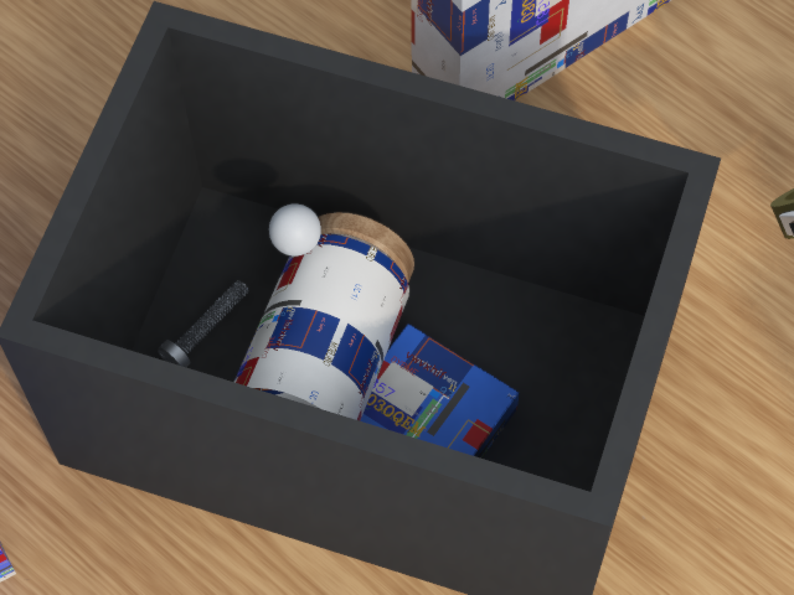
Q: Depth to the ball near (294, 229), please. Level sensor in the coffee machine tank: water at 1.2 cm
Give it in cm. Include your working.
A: Physical span ≈ 2.7 cm
Edges: (269, 229), (320, 229)
Apparent span = 320 − 269 = 51 px
Focal length ≈ 1870 px
Depth = focal length × physical span / apparent span = 1870 × 2.7 / 51 = 99.0 cm
